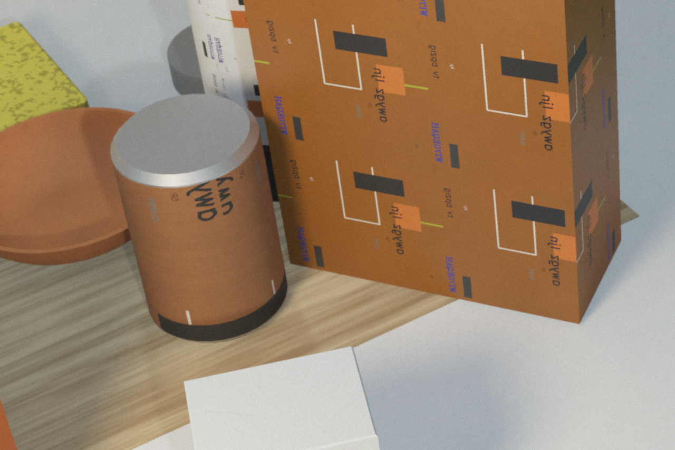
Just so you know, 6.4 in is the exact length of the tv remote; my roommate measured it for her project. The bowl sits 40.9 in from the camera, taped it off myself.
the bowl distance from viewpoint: 40.9 in.
